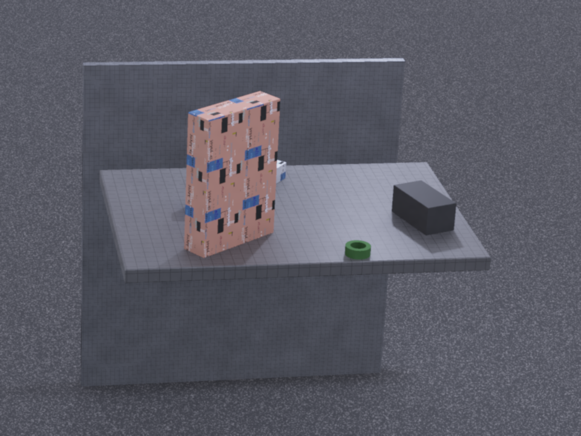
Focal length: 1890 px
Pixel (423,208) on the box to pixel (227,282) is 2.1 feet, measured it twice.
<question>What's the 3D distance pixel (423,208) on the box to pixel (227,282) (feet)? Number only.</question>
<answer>2.1</answer>
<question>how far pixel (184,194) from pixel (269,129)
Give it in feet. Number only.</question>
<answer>0.8</answer>
